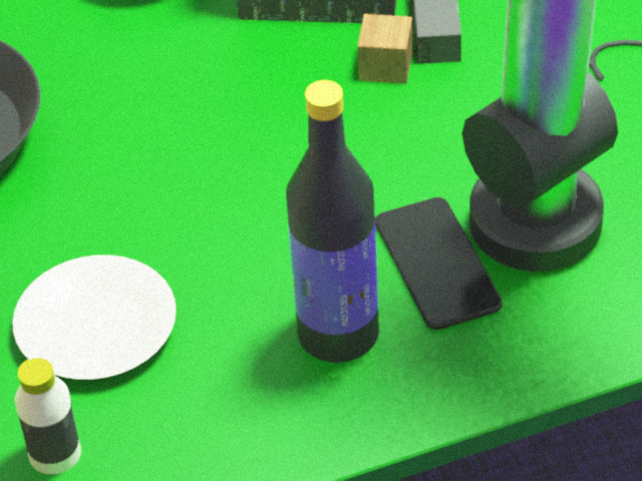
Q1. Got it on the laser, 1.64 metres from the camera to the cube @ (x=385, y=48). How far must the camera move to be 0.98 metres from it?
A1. 0.66 metres

